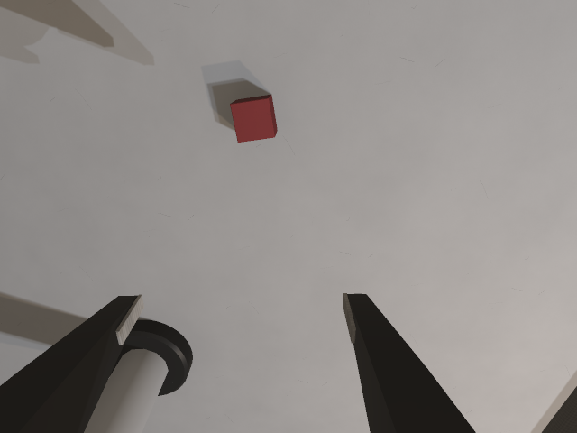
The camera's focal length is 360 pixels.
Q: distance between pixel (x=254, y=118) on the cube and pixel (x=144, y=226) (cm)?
15.1 cm
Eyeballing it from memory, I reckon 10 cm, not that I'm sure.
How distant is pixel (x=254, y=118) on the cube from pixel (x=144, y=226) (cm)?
15.1 cm
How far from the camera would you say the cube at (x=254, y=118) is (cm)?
26.2 cm
